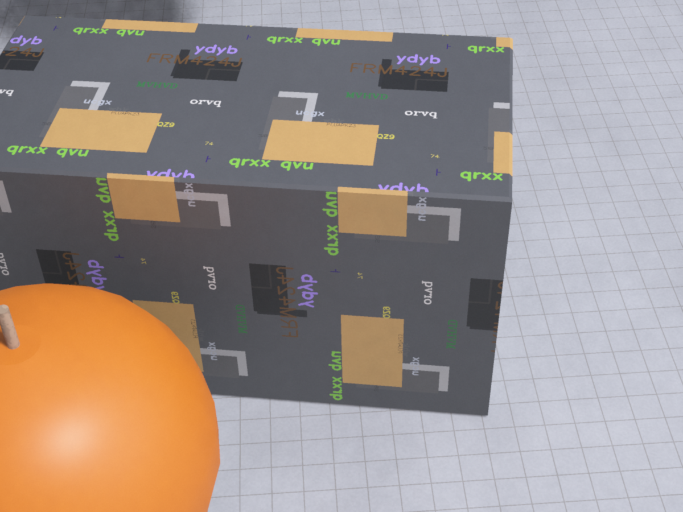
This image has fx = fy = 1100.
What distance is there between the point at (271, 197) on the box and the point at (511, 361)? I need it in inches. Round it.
4
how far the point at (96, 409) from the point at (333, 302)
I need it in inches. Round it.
3
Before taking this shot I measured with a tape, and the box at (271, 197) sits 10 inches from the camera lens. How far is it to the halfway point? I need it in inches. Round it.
5
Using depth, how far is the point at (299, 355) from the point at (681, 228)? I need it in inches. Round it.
6
